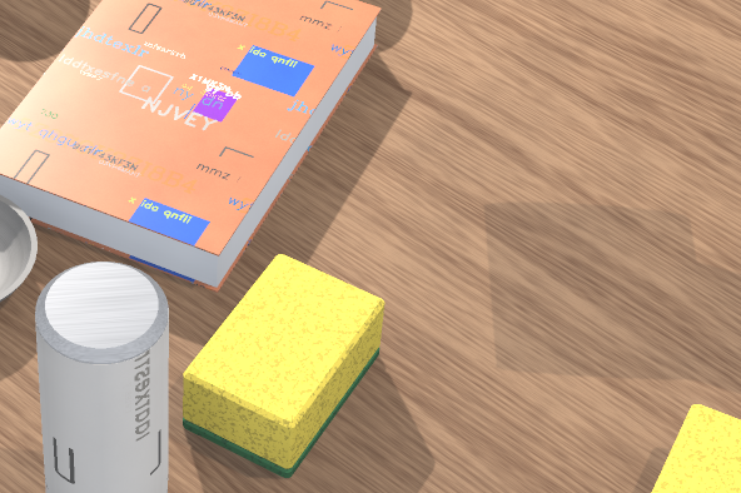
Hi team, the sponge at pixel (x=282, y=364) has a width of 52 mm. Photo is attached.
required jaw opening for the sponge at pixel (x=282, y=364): 52 mm
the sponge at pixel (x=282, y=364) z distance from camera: 782 mm
